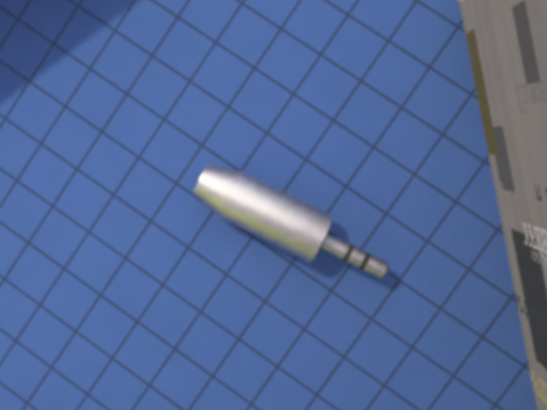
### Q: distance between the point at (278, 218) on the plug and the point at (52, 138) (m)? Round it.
0.05 metres

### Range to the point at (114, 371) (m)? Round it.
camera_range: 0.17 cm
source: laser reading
About 0.17 metres, going by the photo. Is 0.17 cm a typo?

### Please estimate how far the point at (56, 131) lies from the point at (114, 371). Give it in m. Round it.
0.05 metres

